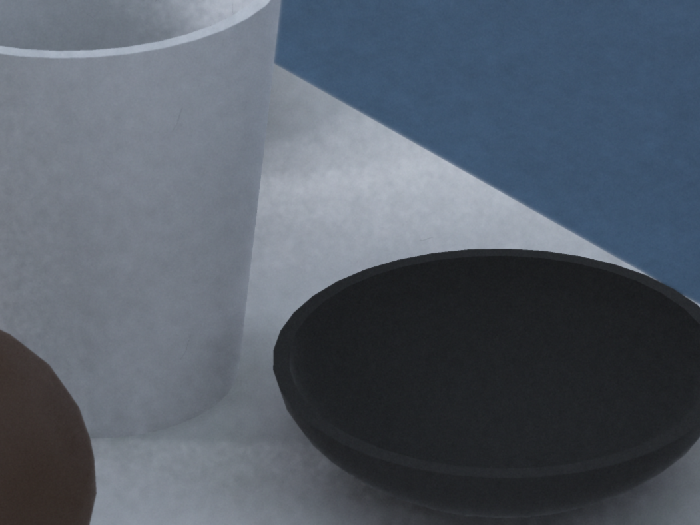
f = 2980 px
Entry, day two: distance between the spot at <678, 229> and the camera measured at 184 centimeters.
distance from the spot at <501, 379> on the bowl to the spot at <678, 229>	136 centimeters
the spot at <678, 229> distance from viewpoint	184 centimeters
